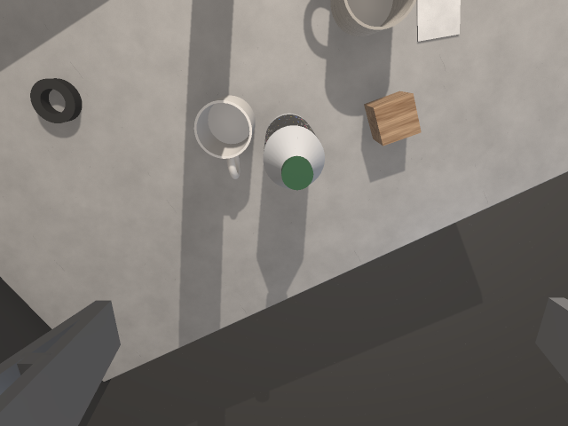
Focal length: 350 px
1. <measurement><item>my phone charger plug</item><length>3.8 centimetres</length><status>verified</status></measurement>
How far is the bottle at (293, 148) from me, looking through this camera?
The camera sees the bottle at (293, 148) at a depth of 35.1 centimetres.
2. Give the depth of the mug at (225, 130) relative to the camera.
Relative to the camera, the mug at (225, 130) sits at a depth of 50.3 centimetres.
